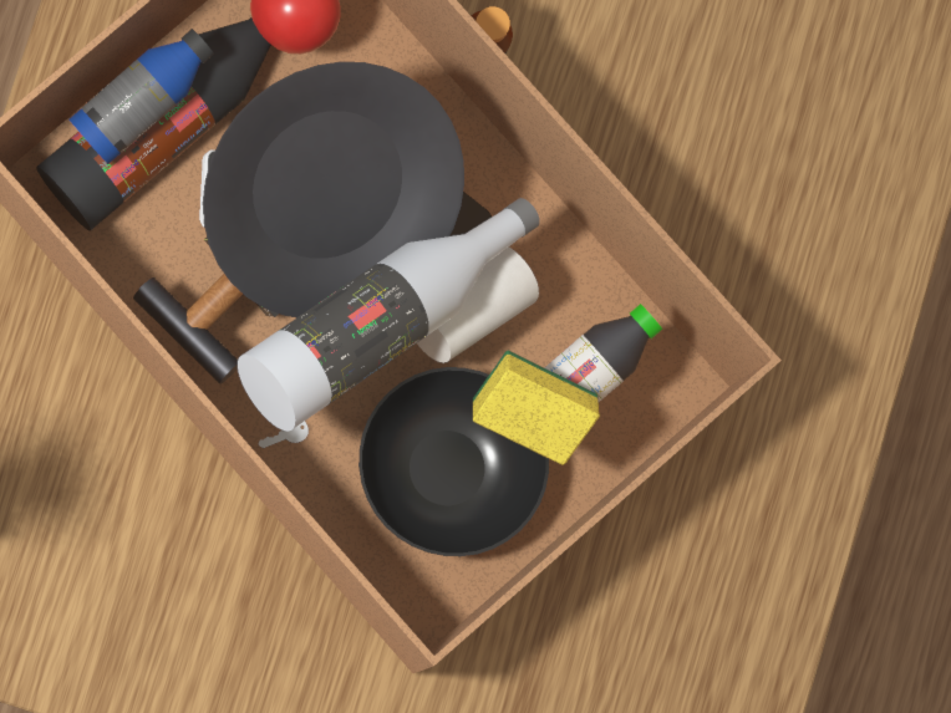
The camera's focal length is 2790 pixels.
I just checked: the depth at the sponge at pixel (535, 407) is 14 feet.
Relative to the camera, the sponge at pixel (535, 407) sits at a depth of 14 feet.
